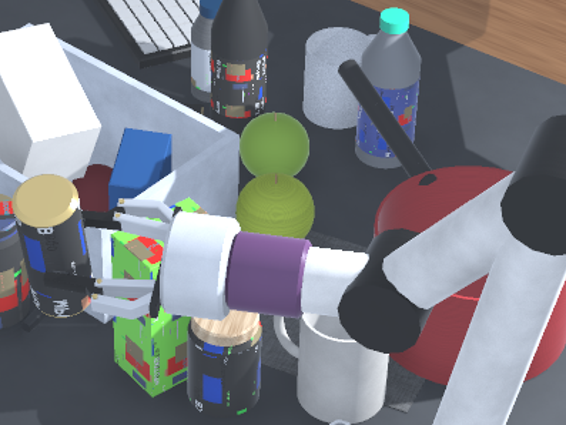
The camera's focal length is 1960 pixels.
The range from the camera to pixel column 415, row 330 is 1.53 metres.
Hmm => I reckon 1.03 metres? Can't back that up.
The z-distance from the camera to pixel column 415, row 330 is 1.53 metres.
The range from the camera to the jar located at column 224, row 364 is 1.78 metres.
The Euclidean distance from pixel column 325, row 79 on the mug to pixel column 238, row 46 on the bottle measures 0.12 metres.
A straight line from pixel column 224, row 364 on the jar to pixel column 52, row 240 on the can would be 0.29 metres long.
